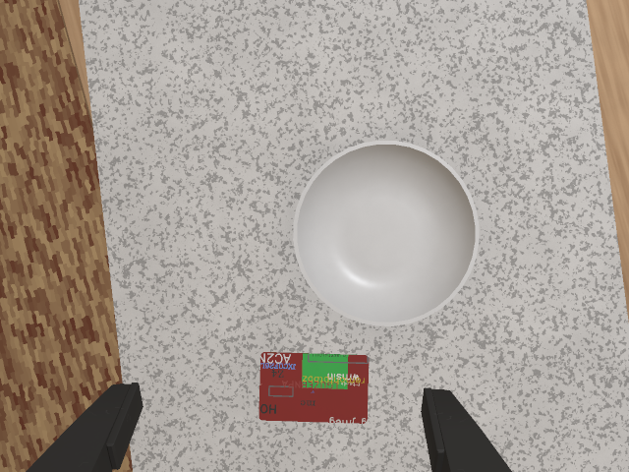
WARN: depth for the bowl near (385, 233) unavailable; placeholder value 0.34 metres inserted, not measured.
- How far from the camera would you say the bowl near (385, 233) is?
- 0.455 metres.
